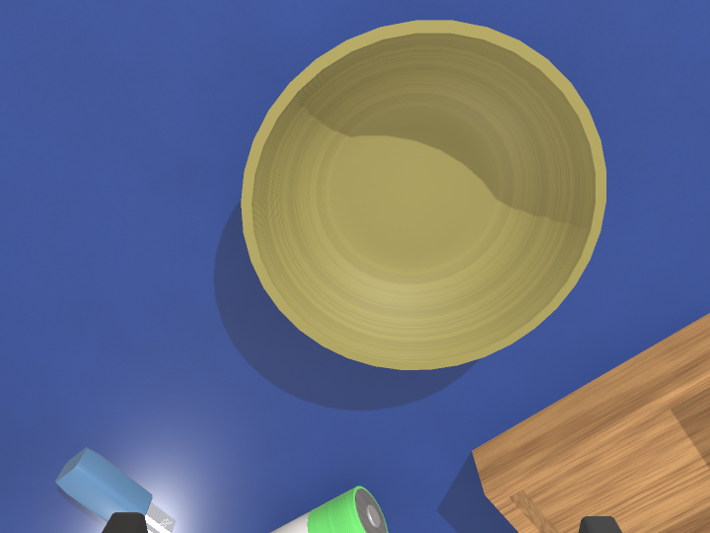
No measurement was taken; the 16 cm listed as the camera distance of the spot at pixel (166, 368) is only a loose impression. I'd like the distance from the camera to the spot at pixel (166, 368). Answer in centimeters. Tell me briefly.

It's 21.9 cm away.

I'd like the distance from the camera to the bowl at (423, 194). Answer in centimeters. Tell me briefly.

That's 18.9 cm.

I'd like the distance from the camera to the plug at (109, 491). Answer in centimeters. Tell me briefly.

The plug at (109, 491) sits about 22.6 cm away.

